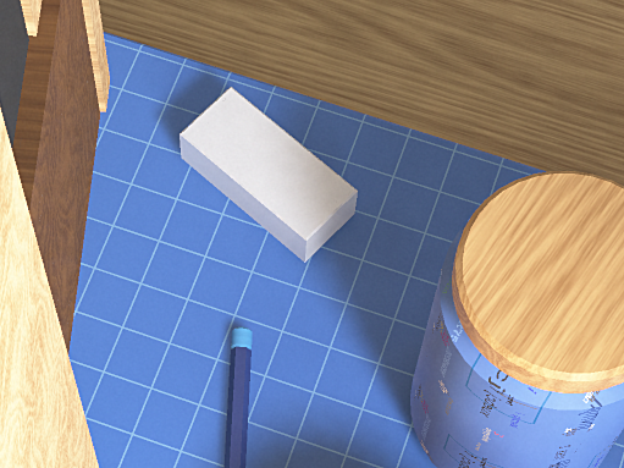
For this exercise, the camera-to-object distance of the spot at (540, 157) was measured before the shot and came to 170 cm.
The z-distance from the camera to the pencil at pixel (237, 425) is 71 cm.
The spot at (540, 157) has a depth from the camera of 170 cm.
